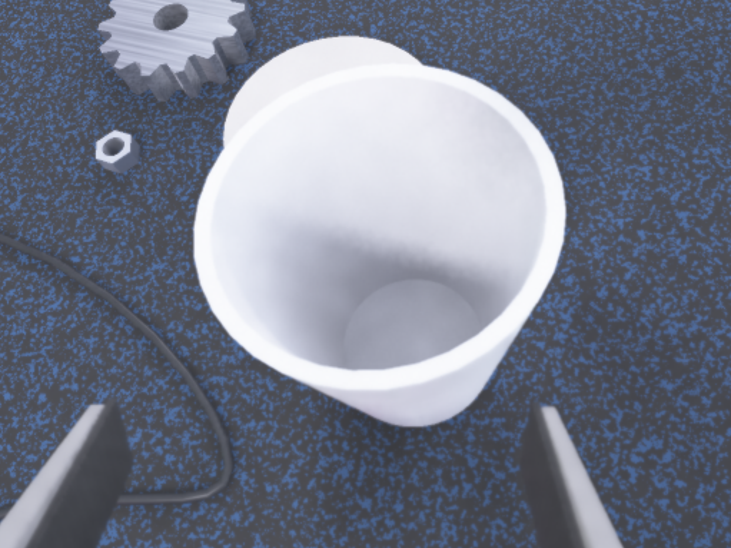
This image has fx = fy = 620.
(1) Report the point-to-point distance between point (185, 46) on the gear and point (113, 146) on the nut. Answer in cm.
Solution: 4.5
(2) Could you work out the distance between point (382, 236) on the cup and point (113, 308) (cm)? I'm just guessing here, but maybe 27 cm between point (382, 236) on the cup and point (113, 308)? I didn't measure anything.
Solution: 9.6
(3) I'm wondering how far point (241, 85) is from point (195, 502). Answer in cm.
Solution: 15
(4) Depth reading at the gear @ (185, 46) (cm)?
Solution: 23.2
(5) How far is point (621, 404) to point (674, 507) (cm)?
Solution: 2.8
